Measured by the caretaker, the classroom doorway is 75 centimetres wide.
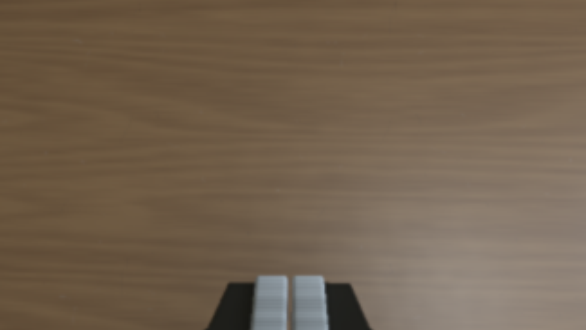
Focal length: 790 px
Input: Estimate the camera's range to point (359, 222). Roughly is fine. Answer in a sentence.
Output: It's roughly 45 centimetres from the lens.
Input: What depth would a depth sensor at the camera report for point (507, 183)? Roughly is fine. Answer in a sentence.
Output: The camera is 45 centimetres from point (507, 183).
